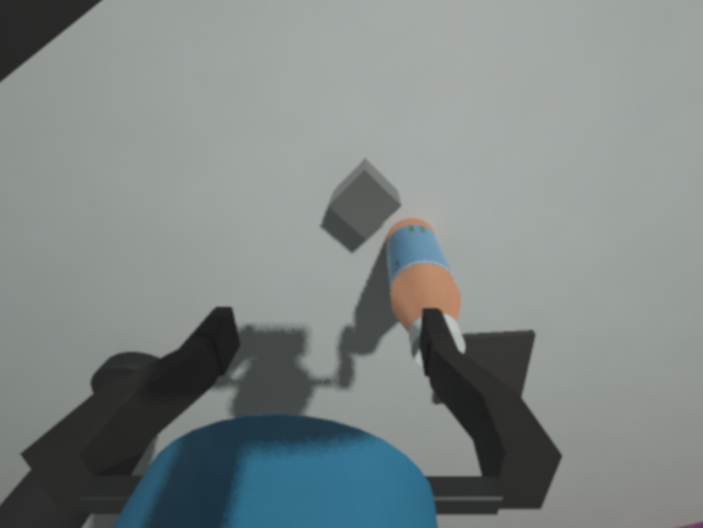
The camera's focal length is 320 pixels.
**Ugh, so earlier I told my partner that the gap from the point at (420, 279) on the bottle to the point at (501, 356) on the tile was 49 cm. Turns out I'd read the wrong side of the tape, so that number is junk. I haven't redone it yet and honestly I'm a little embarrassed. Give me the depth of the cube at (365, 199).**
approx. 23.6 cm

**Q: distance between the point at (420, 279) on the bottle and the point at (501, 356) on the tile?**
approx. 21.7 cm

